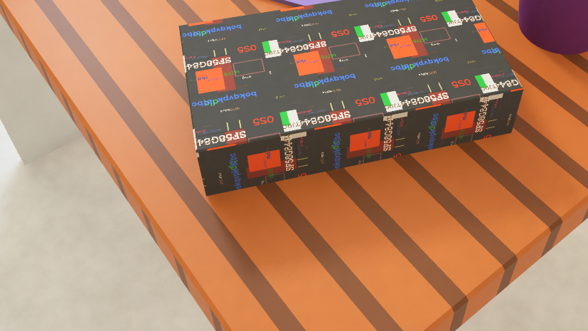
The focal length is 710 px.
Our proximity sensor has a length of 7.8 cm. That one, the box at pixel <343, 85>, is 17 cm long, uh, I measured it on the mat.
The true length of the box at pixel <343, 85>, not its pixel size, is 17 cm.
